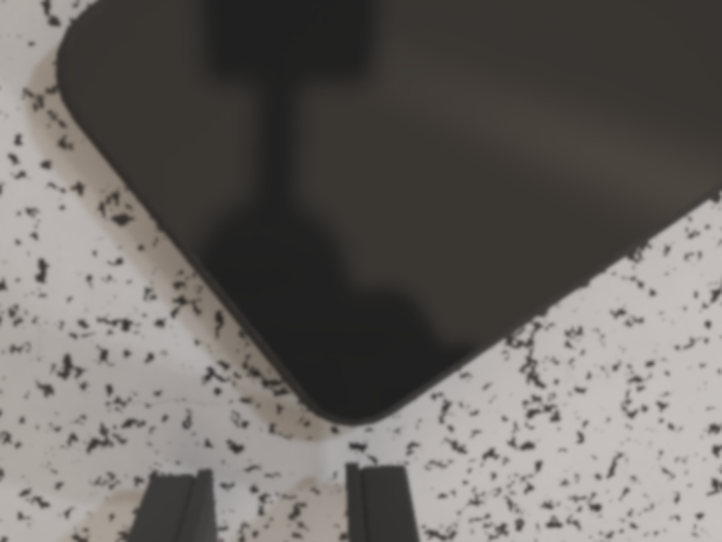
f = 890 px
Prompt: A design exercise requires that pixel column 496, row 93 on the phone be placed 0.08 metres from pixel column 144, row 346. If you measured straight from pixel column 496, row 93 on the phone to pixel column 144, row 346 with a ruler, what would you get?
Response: A straight line from pixel column 496, row 93 on the phone to pixel column 144, row 346 would be 0.068 metres long.

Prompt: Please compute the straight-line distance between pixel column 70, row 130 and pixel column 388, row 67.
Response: The distance from pixel column 70, row 130 to pixel column 388, row 67 is 0.048 metres.

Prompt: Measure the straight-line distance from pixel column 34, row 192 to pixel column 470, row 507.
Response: The vector from pixel column 34, row 192 to pixel column 470, row 507 has a length of 0.09 metres.

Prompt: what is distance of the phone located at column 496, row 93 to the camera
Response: The range from the camera to the phone located at column 496, row 93 is 0.129 metres.

